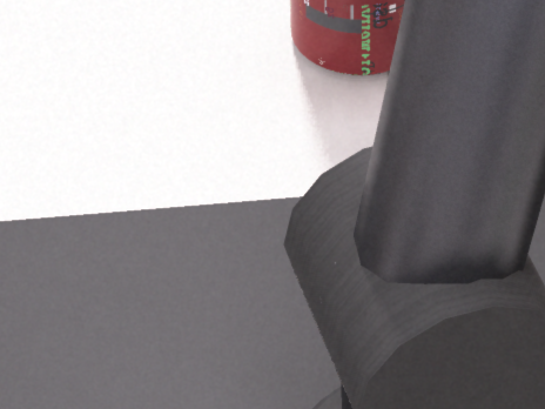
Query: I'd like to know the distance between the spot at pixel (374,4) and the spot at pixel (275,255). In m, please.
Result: approx. 0.138 m
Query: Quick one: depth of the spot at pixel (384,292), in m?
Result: approx. 0.95 m
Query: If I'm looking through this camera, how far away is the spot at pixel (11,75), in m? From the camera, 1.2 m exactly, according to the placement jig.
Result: 1.2 m
